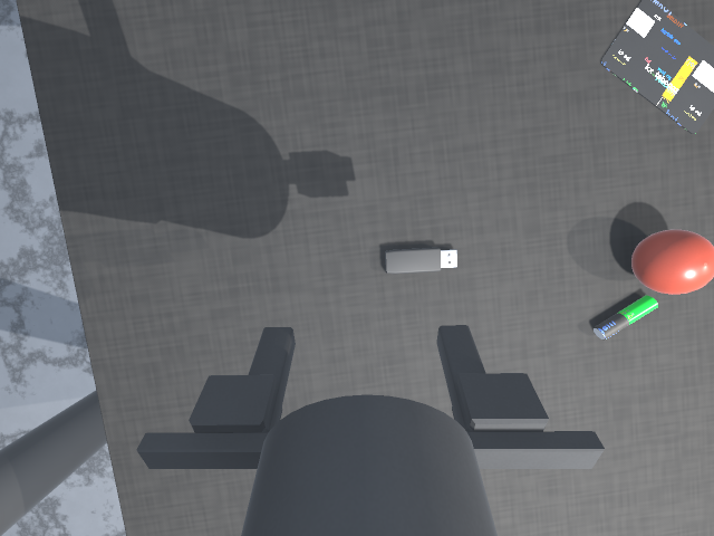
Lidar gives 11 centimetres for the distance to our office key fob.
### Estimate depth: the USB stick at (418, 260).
24 centimetres

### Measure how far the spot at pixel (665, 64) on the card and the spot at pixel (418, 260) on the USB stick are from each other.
22 centimetres

